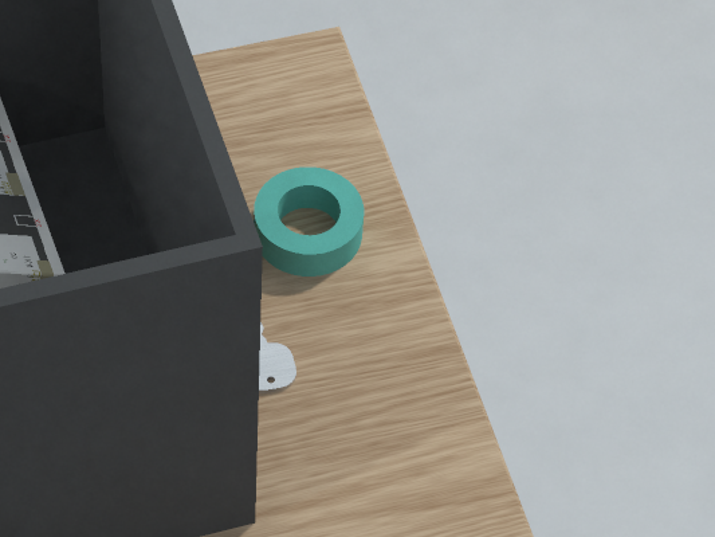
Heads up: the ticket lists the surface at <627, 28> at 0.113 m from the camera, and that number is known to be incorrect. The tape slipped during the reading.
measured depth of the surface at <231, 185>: 1.067 m
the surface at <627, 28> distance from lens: 2.445 m
